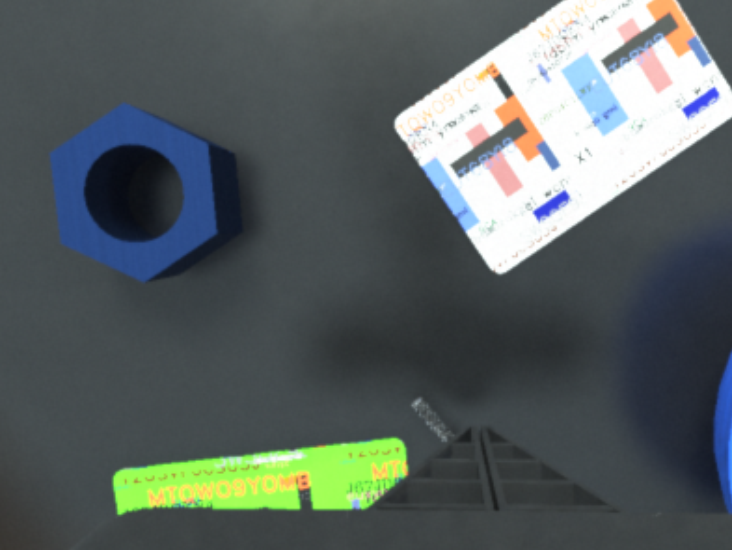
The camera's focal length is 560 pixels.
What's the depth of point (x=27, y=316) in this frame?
177 mm
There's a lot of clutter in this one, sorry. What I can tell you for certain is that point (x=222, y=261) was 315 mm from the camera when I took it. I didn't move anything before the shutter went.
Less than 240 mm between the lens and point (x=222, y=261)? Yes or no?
No
